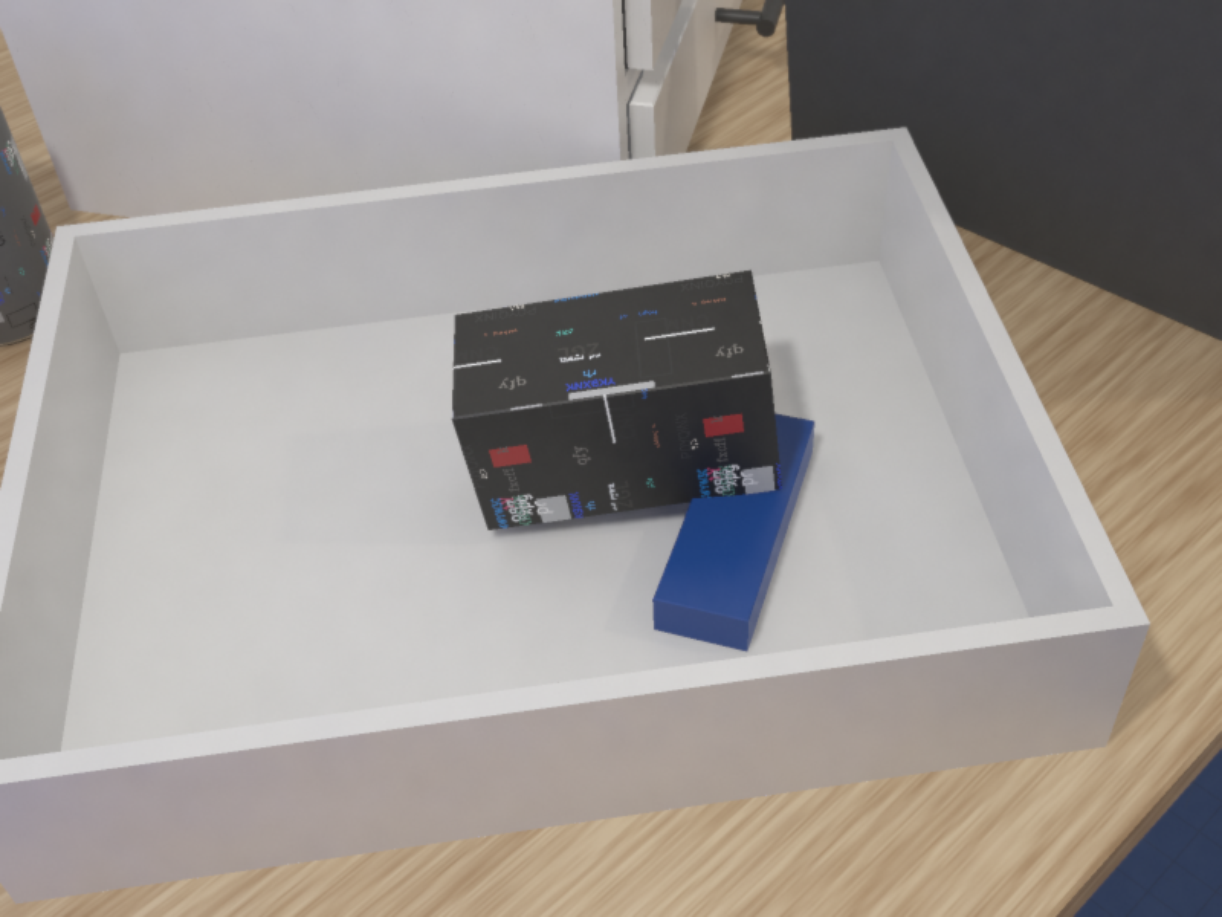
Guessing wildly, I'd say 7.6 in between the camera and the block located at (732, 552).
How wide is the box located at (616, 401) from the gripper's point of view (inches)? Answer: 4.9
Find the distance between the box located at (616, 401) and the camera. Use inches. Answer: 22.2
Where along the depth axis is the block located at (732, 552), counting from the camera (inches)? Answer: 23.1
